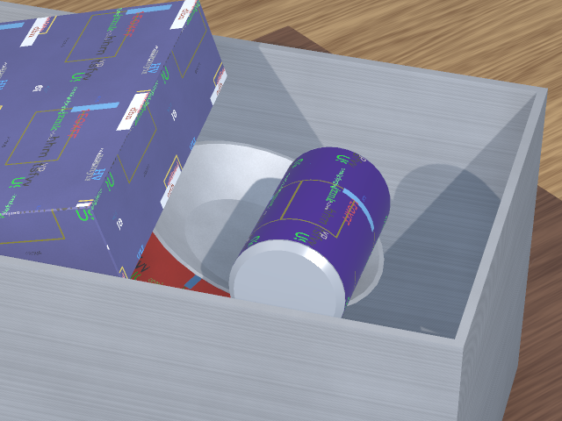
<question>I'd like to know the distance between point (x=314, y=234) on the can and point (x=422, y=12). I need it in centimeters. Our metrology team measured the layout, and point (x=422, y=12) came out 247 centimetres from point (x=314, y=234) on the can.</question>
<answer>247 centimetres</answer>
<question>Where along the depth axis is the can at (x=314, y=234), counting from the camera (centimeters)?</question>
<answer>127 centimetres</answer>
